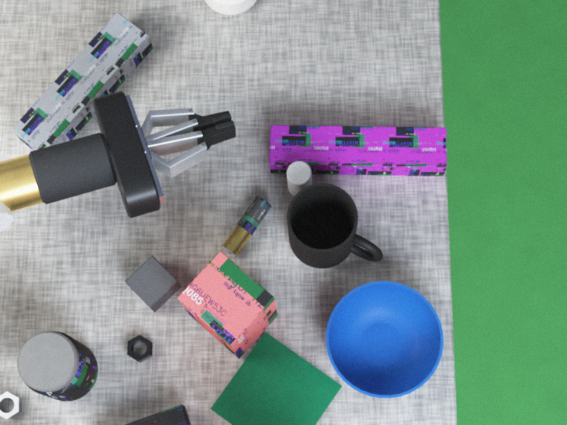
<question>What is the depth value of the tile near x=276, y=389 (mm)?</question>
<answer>1173 millimetres</answer>
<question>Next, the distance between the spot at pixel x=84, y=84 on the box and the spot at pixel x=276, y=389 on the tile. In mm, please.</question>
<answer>407 millimetres</answer>
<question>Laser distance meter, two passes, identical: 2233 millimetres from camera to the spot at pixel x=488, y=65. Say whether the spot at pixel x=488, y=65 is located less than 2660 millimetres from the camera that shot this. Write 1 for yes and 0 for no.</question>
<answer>1</answer>
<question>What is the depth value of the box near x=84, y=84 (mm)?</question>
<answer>1228 millimetres</answer>
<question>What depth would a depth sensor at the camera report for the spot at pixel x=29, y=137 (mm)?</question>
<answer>1214 millimetres</answer>
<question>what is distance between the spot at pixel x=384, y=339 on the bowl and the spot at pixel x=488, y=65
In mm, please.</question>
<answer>1184 millimetres</answer>
